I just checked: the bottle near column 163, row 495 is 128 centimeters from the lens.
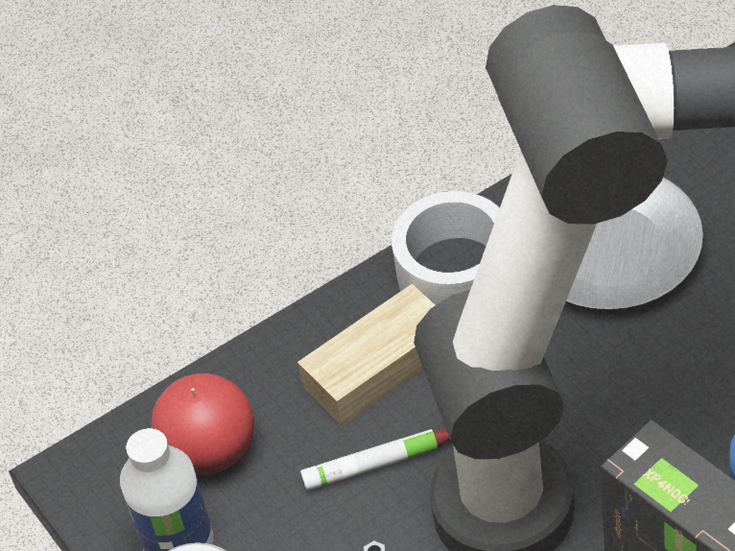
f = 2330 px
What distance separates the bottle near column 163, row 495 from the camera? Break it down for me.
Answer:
Distance from the camera ≈ 128.0 cm, as given
There's nothing to calculate: the depth is 128.0 cm.
